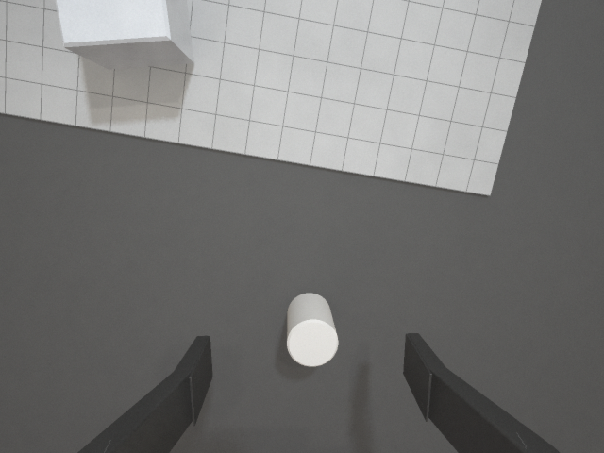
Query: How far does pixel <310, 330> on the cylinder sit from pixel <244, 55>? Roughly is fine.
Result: I get 15 centimeters.
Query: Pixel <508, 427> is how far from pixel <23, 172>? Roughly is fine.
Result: approx 26 centimeters
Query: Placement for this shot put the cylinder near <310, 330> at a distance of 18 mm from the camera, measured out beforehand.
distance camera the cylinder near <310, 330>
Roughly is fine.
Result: It looks closer to 18 centimeters, so I'd double-check that 18 mm.
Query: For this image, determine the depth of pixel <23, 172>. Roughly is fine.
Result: The depth is 20 centimeters.
